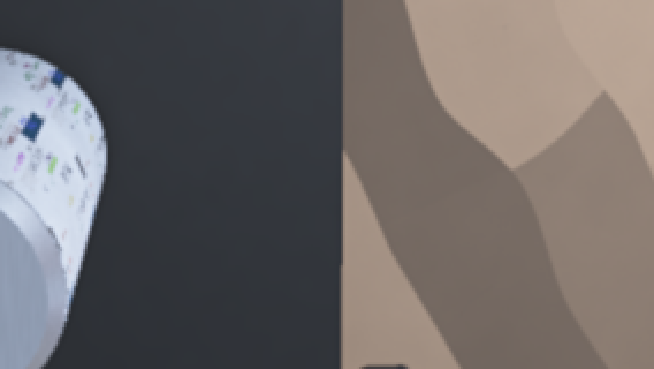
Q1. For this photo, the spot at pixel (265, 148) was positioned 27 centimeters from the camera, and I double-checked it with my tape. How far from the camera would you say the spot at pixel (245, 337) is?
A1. Depth: 29.2 centimeters.

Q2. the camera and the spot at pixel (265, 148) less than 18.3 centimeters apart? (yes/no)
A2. No.

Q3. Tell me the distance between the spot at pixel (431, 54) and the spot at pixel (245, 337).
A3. I get 10.2 centimeters.

